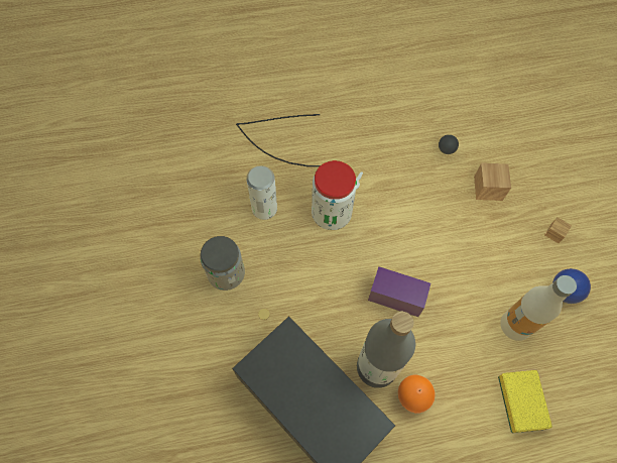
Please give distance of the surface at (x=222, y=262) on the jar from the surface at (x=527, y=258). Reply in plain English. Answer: That's roughly 23.9 in.
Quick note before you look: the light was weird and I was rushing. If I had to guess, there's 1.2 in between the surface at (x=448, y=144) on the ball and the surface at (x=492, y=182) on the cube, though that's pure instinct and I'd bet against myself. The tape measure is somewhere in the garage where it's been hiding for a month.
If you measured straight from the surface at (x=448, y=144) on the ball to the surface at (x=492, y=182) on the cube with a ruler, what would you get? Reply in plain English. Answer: Estimated: 5 in.
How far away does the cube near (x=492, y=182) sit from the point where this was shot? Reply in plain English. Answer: The depth is 45.7 in.
